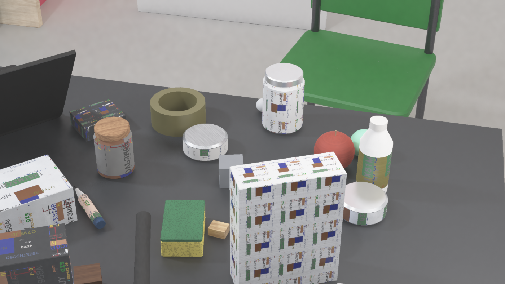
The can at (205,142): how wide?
0.08 meters
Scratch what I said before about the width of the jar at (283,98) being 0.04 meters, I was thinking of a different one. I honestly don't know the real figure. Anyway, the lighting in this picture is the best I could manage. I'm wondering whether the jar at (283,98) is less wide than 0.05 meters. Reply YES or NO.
NO
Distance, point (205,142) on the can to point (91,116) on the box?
0.24 meters
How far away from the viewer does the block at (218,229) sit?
1.37 meters
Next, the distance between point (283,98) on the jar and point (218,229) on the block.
0.33 meters
